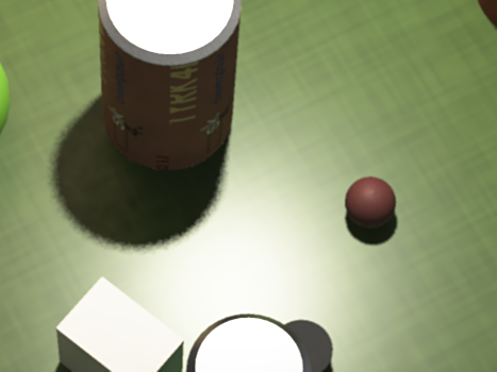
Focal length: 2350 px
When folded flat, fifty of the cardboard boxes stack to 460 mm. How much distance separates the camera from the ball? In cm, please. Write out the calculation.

Physical size ≈ 2.4 cm
Opposite edges: (345, 201), (395, 201)
Size in pixels = 395 - 345 = 50 px
Distance = focal length · physical size / size in pixels = 2350 · 2.4 / 50 = 112.8 cm
